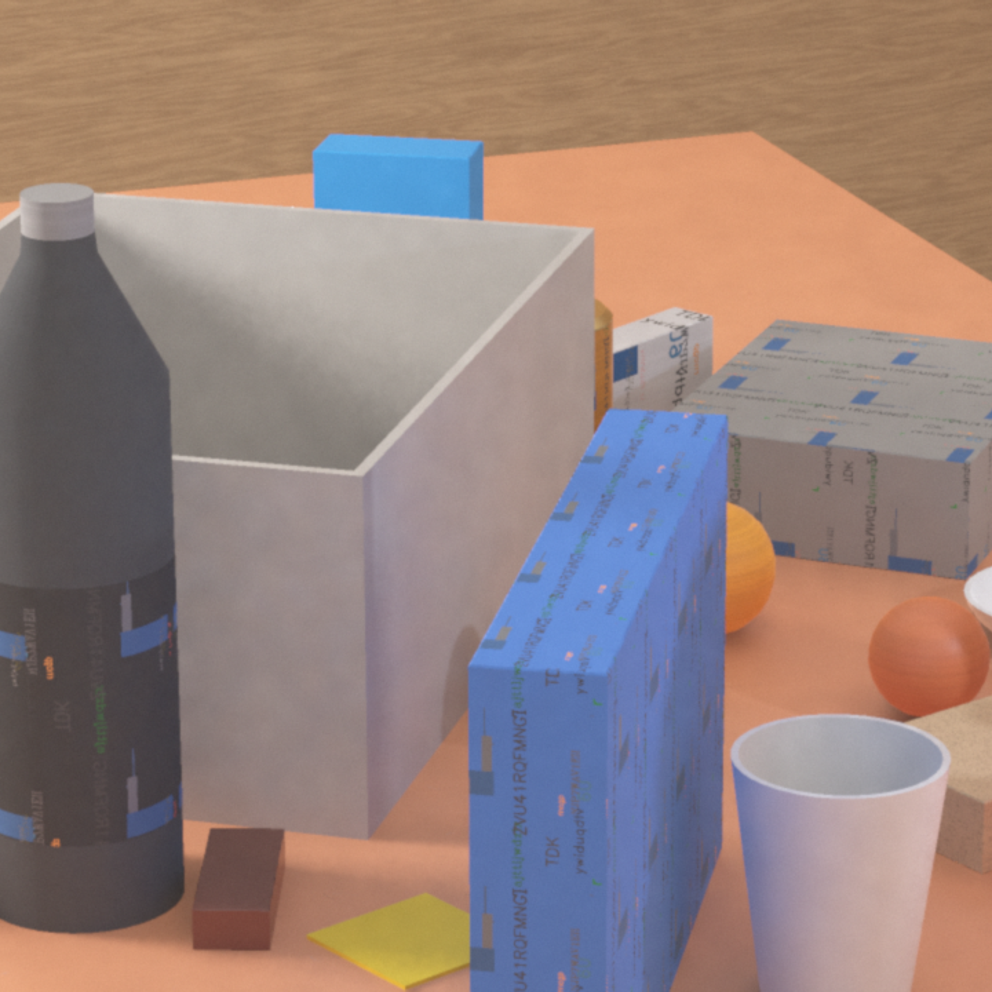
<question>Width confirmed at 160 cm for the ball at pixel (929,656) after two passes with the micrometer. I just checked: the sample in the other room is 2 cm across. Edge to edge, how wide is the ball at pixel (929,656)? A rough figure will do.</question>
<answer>I think there's been a mix-up: it looks like 6 cm, not 160 cm.</answer>
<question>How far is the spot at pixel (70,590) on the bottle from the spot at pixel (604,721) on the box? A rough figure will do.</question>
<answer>Somewhere around 30 cm.</answer>
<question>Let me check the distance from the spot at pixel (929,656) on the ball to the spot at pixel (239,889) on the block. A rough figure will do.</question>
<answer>approx 38 cm</answer>
